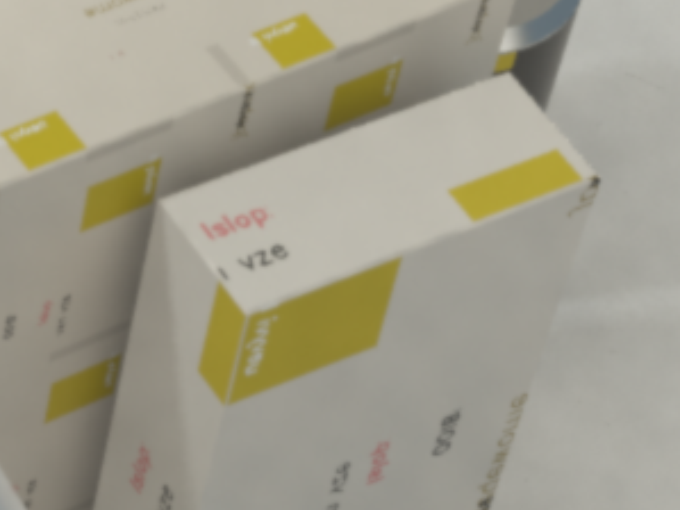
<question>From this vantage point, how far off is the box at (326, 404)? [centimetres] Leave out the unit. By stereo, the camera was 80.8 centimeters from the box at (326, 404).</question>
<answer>80.8</answer>
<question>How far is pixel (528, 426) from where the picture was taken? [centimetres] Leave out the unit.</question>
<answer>99.1</answer>
